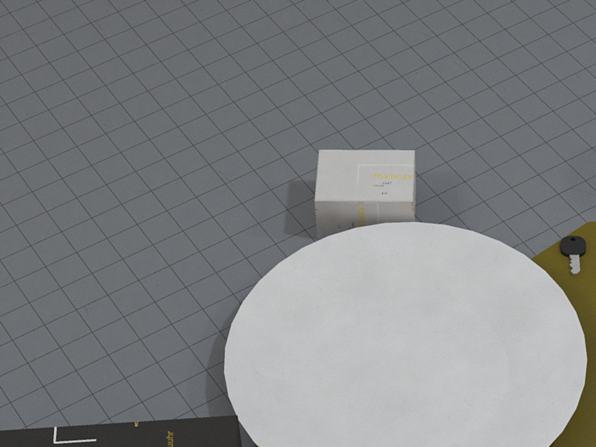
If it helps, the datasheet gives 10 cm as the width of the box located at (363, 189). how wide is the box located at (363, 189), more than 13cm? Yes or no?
No
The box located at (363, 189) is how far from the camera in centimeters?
190cm
